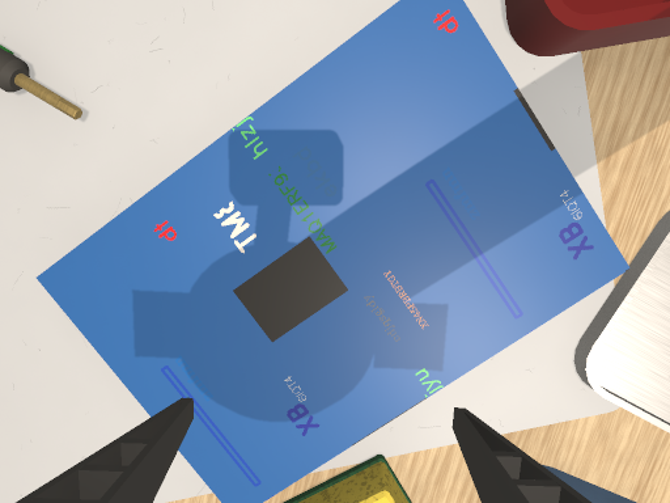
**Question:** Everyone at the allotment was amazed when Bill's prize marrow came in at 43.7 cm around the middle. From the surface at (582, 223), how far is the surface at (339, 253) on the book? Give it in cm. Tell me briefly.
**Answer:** ~11.6 cm

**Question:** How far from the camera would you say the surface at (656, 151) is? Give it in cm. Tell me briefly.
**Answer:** Around 22.2 cm.

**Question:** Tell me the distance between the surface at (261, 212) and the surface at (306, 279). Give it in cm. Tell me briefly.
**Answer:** Roughly 3.9 cm.

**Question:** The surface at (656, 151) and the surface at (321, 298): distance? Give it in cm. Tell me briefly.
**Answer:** Close to 19 cm.

